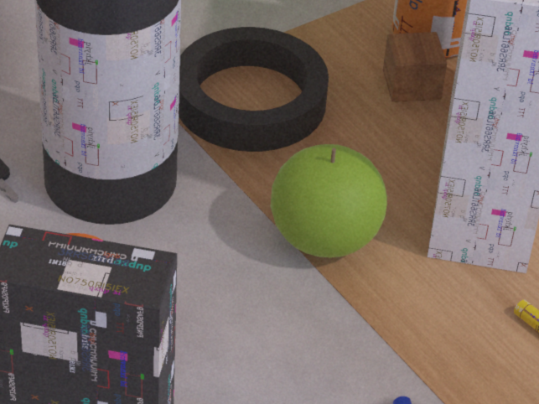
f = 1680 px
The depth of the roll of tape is 43.7in.
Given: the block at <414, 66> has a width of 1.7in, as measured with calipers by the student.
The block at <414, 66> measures 1.7in across.
